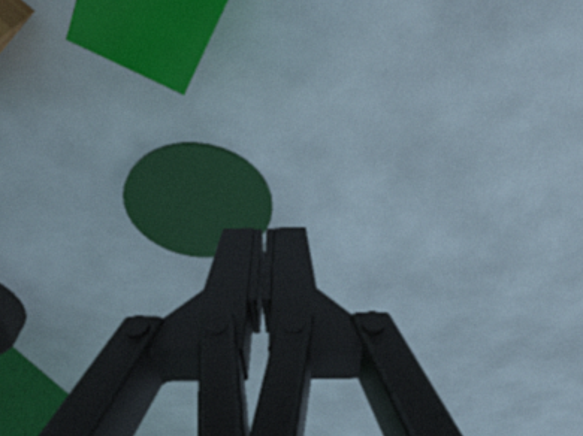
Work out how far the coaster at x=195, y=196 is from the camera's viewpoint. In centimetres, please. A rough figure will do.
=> Around 28 cm
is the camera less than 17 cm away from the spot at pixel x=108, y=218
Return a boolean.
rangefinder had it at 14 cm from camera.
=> True
